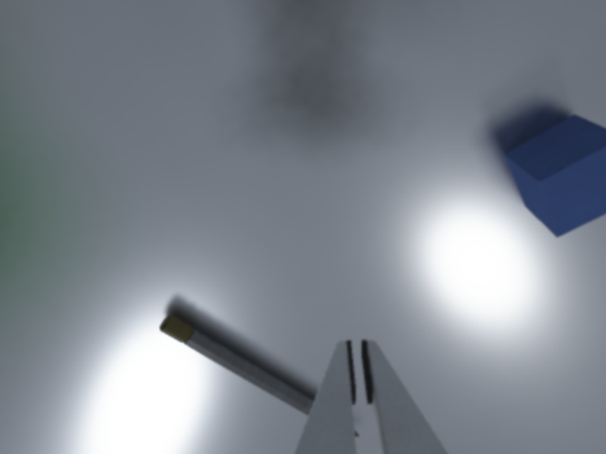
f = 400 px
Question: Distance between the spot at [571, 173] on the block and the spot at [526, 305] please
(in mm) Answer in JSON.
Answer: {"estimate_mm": 82}

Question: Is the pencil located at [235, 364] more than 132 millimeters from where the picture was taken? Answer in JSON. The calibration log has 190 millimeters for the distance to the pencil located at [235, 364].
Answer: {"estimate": true}

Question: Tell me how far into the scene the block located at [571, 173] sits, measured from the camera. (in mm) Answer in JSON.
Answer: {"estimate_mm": 123}

